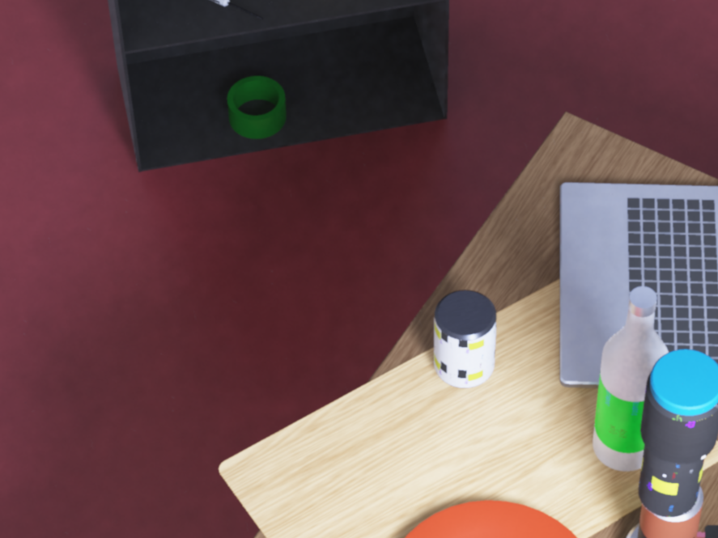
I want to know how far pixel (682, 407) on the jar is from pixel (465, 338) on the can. About 0.45 m.
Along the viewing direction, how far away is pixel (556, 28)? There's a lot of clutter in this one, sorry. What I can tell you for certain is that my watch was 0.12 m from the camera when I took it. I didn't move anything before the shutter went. About 4.28 m.
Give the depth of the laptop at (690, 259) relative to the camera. About 3.15 m.
